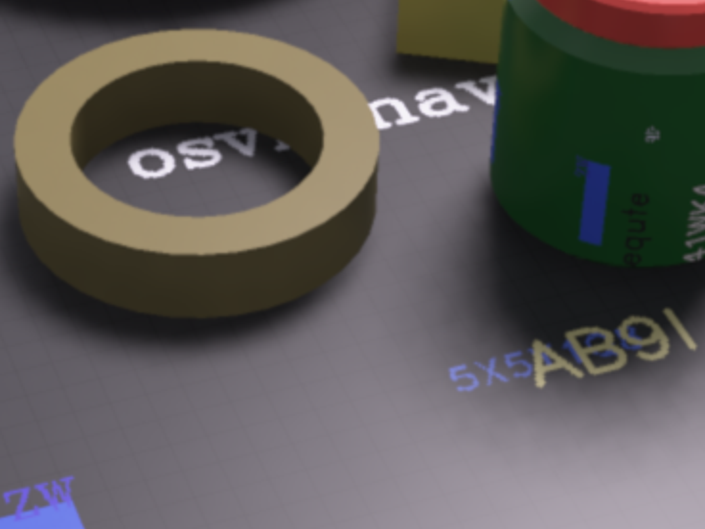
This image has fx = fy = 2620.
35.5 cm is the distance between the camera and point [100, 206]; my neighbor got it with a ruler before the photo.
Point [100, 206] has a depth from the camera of 35.5 cm.
